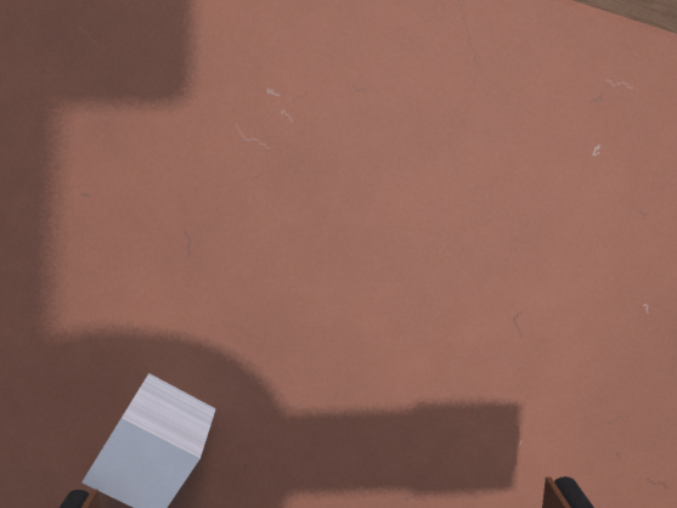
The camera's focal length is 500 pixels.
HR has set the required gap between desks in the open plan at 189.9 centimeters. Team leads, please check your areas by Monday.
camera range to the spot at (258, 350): 13.4 centimeters.
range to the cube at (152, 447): 11.7 centimeters.
